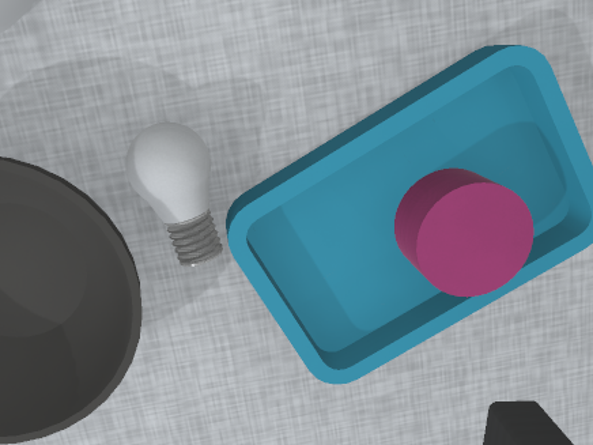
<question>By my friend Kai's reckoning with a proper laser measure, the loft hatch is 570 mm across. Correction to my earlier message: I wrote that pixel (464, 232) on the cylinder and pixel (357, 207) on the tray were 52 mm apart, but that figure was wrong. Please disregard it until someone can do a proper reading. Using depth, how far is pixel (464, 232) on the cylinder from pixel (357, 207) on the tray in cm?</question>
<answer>Around 4 cm, point to point.</answer>
